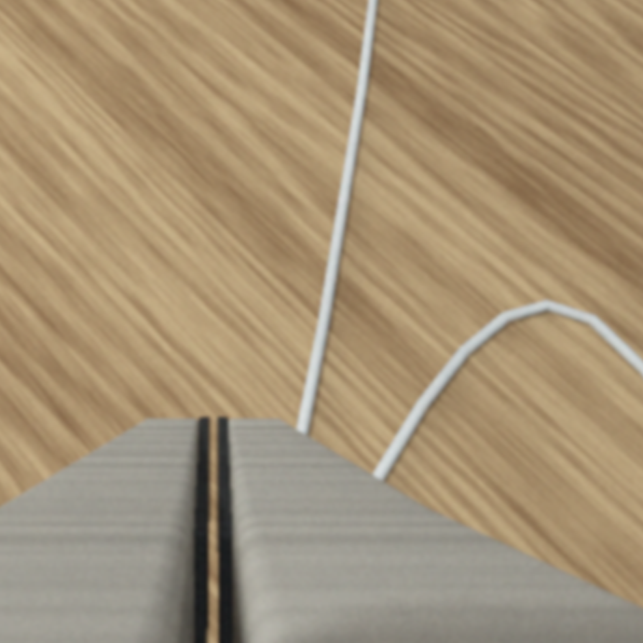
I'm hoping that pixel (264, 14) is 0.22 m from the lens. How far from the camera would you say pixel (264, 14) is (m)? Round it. 0.26
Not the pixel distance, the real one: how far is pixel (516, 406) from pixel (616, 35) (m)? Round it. 0.14
